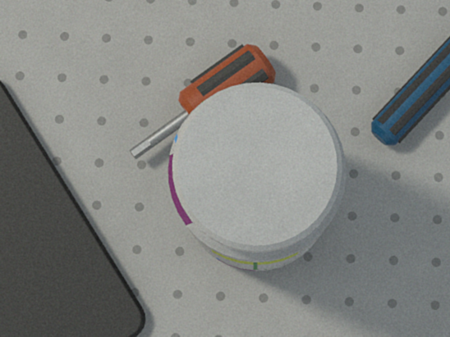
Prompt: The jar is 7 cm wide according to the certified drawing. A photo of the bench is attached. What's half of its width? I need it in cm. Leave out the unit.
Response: 3.5

